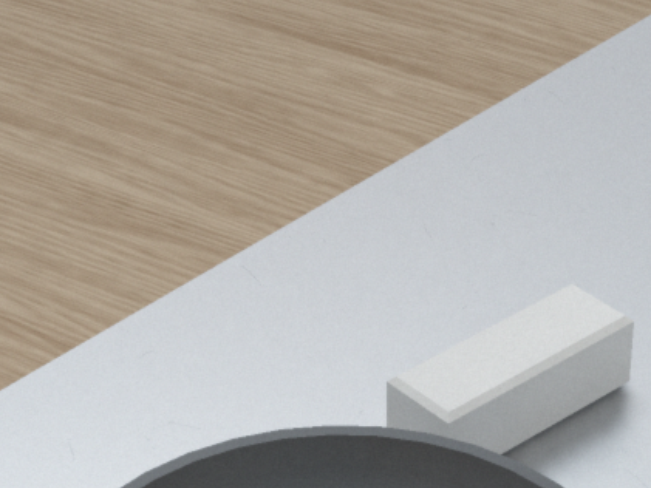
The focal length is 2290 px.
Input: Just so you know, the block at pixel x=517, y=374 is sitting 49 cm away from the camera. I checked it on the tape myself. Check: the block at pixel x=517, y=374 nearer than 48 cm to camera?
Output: no
